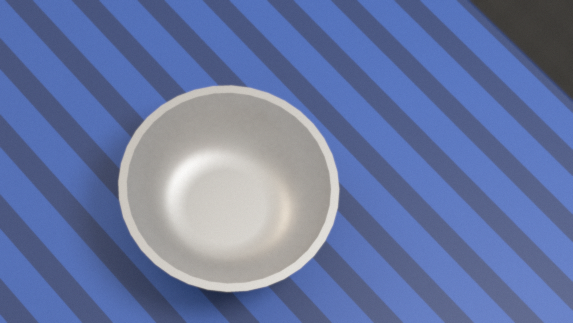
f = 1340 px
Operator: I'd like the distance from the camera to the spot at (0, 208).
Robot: Approximately 504 mm.
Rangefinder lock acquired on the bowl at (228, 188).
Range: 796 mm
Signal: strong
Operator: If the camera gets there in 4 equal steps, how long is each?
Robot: 199 mm.
